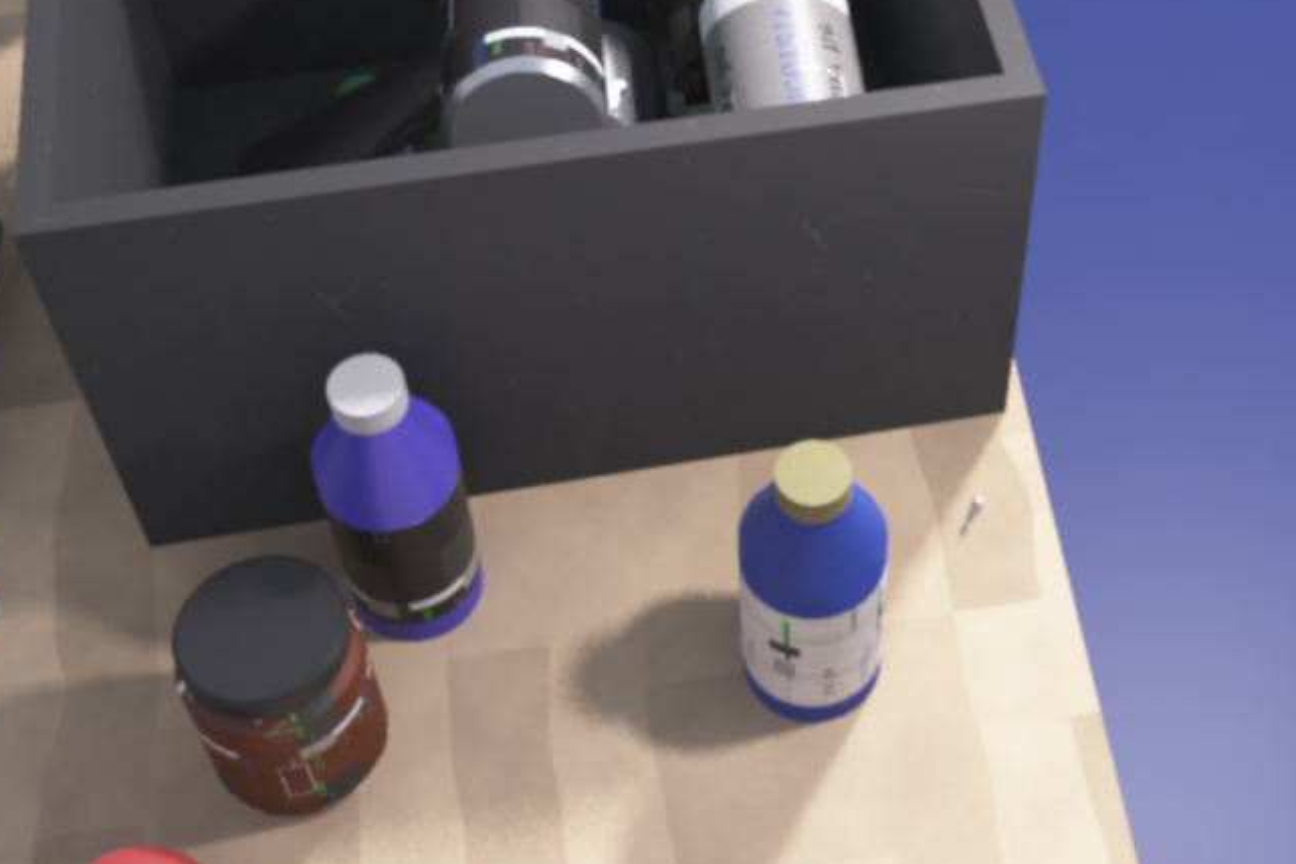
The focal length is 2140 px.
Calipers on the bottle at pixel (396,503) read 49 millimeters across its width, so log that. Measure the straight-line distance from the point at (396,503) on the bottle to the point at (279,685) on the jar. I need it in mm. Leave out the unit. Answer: 75
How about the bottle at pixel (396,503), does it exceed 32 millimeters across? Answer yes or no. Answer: yes
